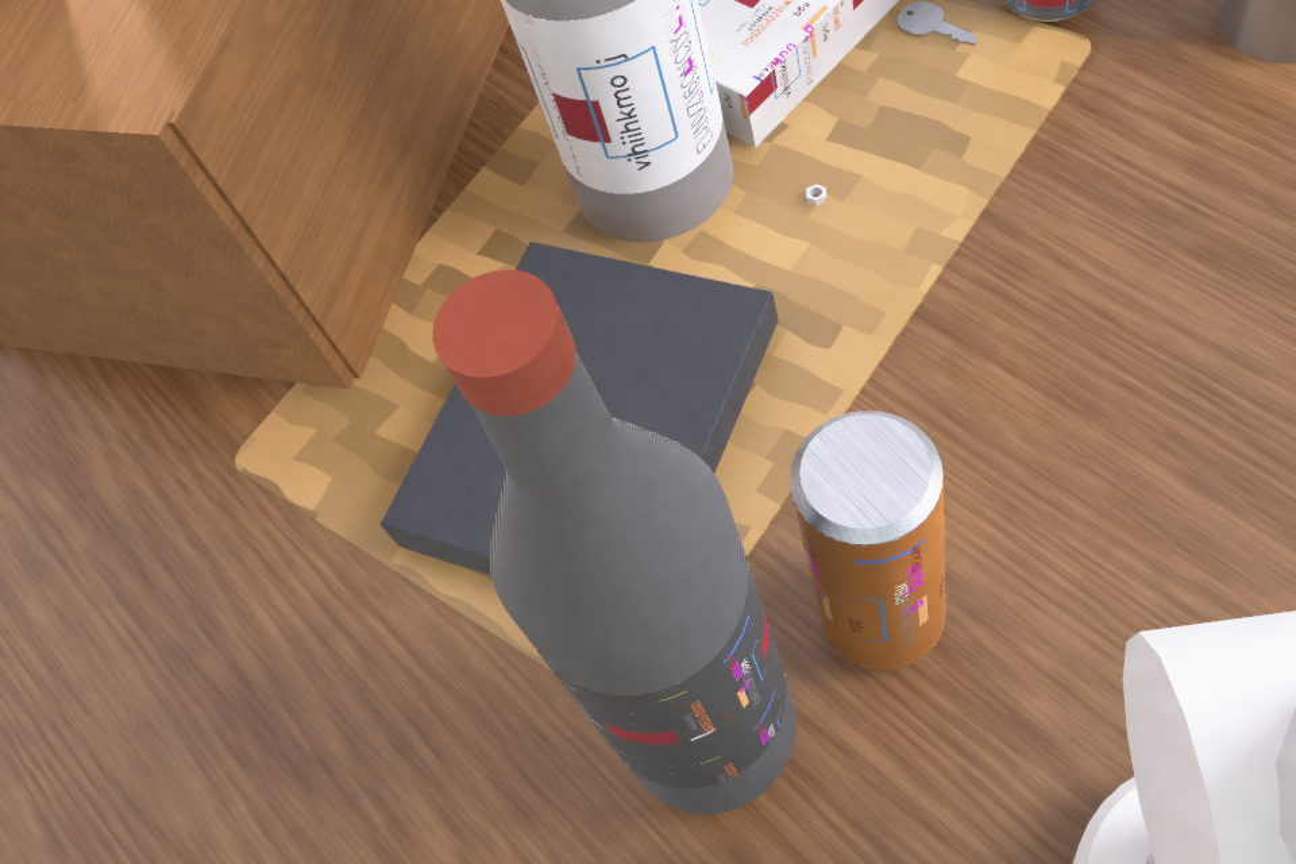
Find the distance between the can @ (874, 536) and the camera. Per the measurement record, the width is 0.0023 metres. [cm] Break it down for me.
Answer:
0.0023 metres can't be right, so I'll go by the picture.
Actual span ≈ 5.1 cm
Opposite edges: (803, 542), (944, 539)
Apparent span = √((944 - 803)² + (542 - 539)²) = 141 px
Focal length ≈ 1290 px
Distance = focal length × actual span / apparent span = 1290 × 5.1 / 141 = 46.7 cm
